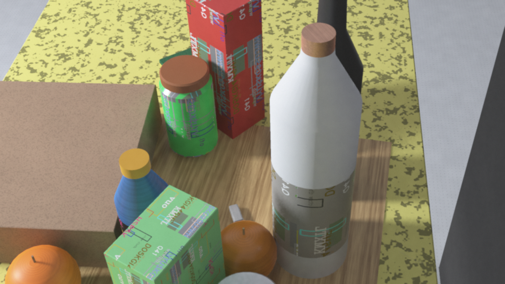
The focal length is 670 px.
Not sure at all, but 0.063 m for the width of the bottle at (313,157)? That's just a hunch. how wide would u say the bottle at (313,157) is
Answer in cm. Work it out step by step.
Depth ≈ 66.1 cm
Edge pixels: (271, 150), (357, 150)
Apparent size = 357 − 271 = 86 px
Actual size = depth × apparent size / focal length = 66.1 × 86 / 670 = 8.5 cm
